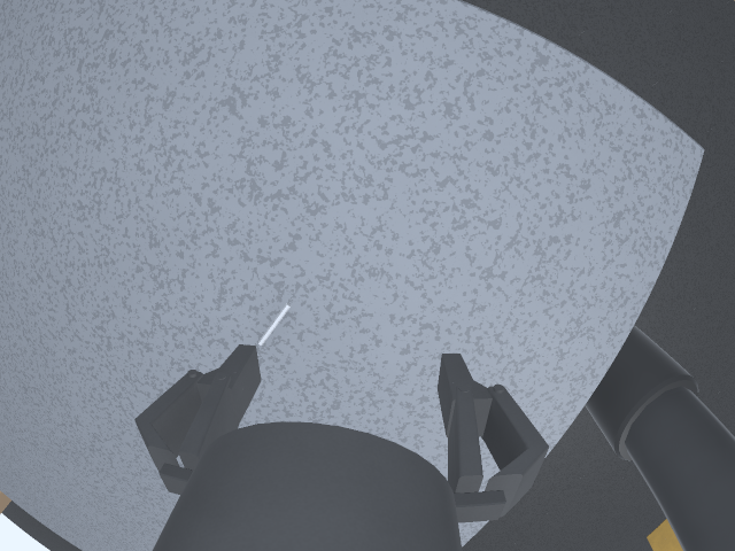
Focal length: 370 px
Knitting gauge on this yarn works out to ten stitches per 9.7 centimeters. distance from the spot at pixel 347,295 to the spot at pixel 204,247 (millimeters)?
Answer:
88 mm
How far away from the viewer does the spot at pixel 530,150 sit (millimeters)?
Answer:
173 mm
